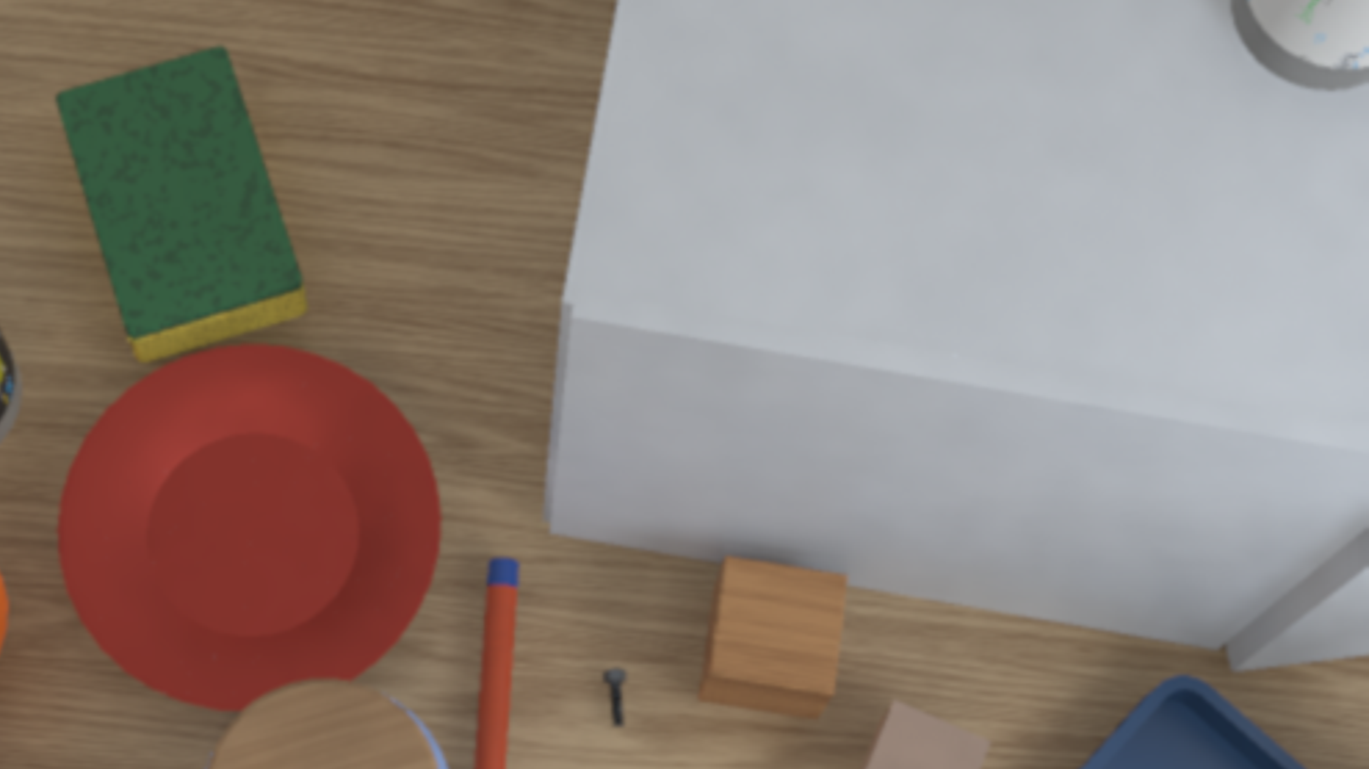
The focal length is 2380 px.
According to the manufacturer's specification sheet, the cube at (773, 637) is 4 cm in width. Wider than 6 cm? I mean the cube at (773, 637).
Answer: No.
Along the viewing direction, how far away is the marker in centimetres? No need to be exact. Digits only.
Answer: 78
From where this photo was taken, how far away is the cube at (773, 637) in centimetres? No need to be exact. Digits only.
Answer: 75
